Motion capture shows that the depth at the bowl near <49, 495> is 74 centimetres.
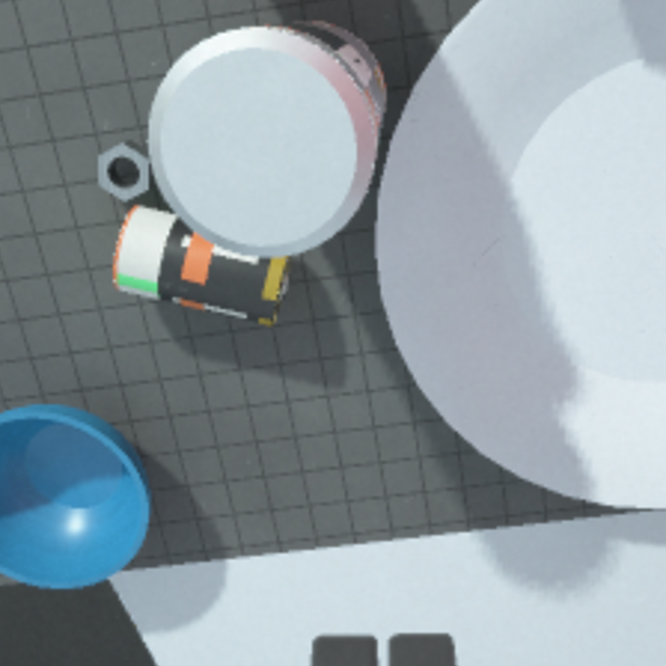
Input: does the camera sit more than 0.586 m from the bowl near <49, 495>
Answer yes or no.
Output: Yes
